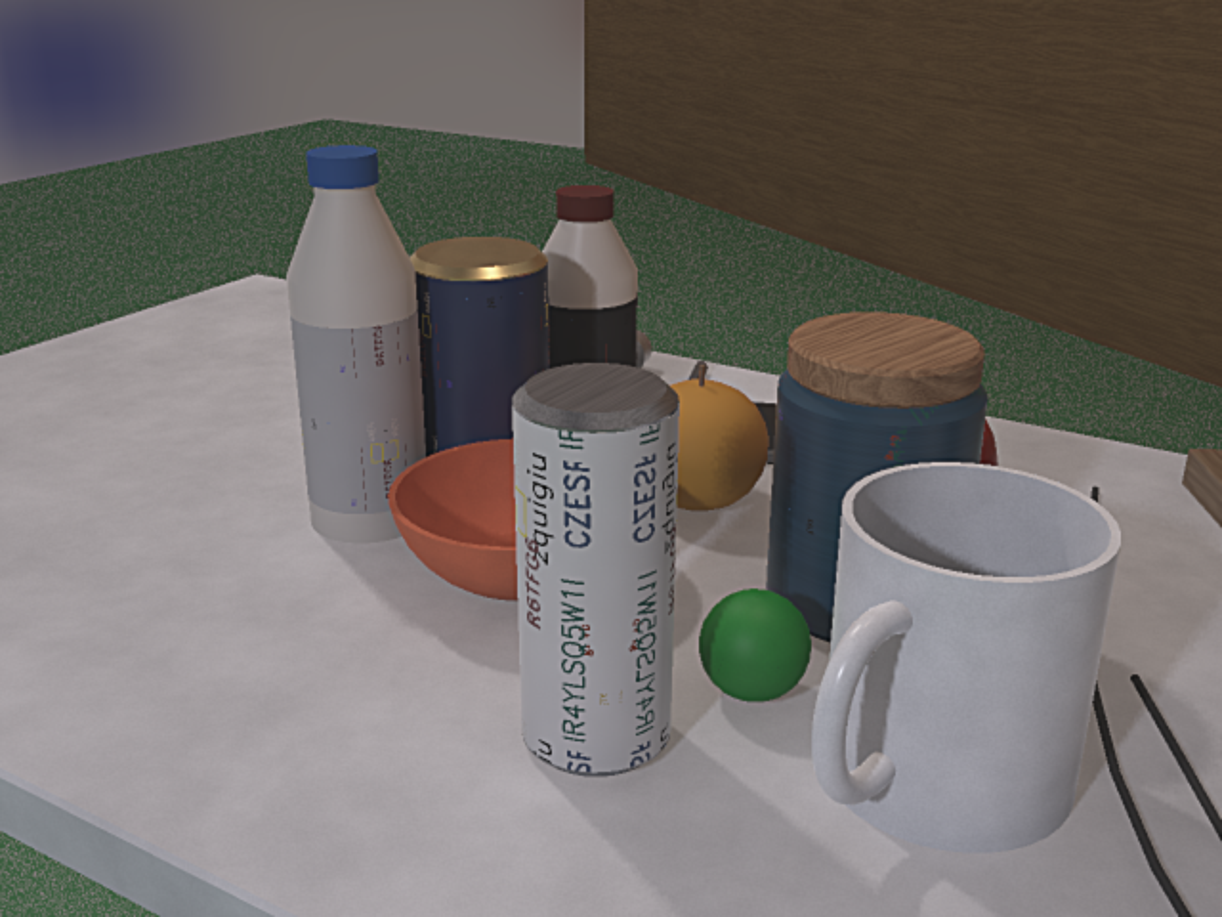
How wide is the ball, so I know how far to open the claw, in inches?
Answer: 1.6 inches
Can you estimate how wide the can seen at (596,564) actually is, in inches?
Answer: 2 inches
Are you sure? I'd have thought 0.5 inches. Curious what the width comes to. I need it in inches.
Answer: 2 inches
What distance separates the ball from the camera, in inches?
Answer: 18.2 inches
